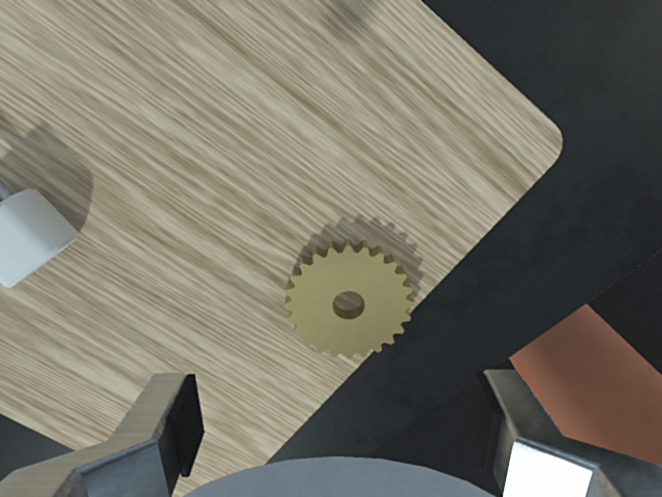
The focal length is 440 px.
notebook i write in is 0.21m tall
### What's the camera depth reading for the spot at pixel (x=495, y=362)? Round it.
0.21m

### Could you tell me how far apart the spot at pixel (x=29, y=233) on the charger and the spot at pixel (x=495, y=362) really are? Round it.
0.2m

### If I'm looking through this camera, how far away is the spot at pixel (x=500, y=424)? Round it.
0.1m

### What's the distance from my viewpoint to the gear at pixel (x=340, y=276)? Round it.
0.18m

